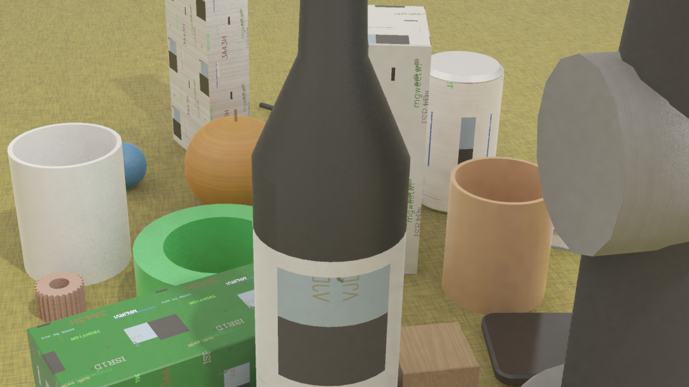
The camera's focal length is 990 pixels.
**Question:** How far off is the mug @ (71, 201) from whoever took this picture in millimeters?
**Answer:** ~674 mm

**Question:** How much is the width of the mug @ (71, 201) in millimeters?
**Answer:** ~76 mm

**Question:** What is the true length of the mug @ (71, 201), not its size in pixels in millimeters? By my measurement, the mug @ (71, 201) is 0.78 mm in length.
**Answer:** I think there's been a mix-up: it looks like 113 mm, not 0.78 mm.

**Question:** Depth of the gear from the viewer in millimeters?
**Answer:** ~653 mm

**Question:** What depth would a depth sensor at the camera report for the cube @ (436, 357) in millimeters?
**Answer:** ~565 mm

